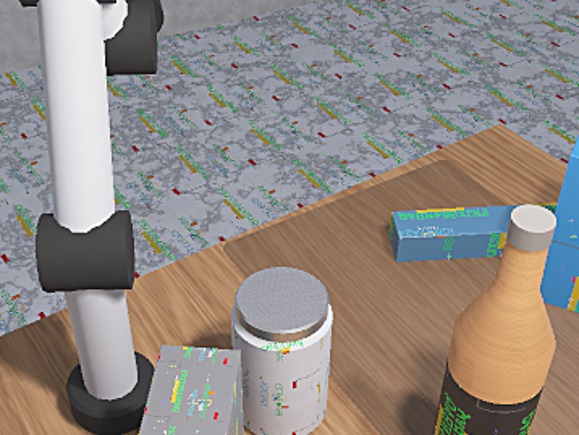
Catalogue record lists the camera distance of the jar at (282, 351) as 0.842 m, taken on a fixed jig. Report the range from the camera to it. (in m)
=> The camera is 0.842 m from the jar at (282, 351).
